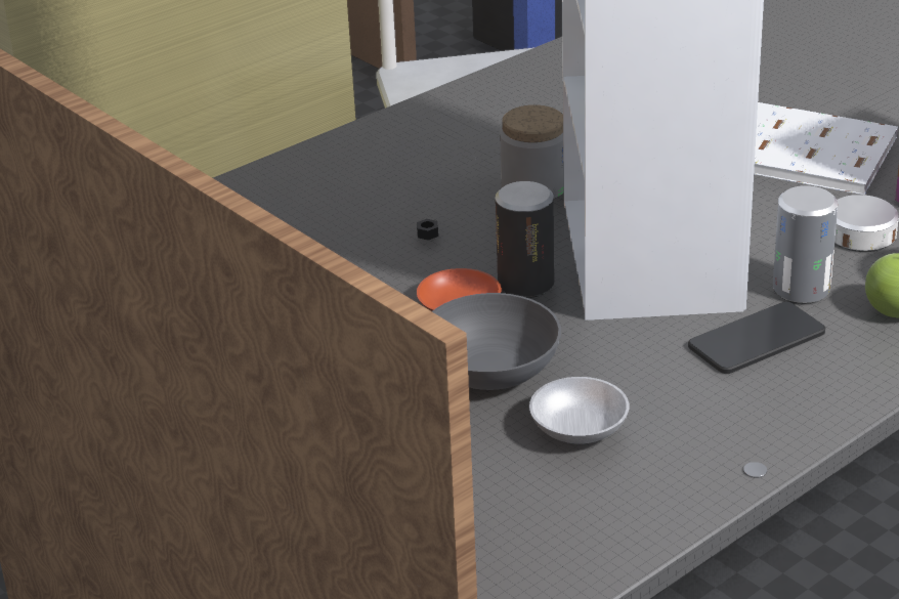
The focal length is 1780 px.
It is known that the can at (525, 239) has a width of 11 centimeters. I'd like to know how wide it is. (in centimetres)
11 centimetres
